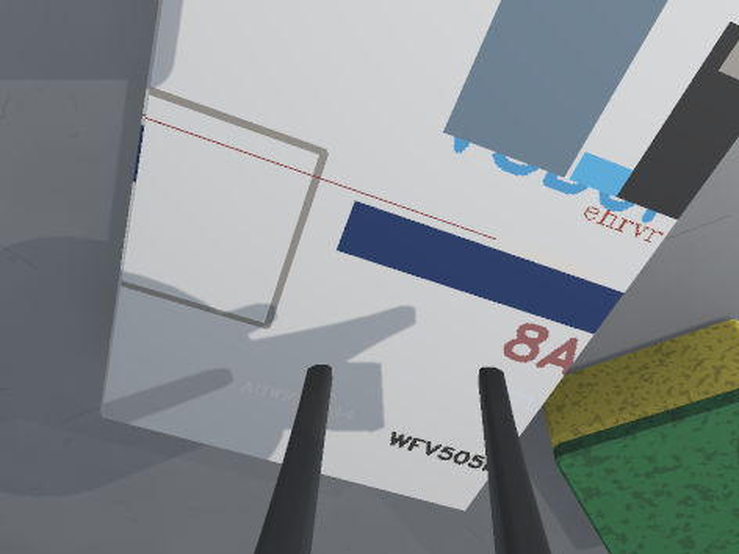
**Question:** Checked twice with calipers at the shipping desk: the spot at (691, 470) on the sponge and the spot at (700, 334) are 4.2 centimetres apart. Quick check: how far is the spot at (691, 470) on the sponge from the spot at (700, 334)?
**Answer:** 4.2 centimetres

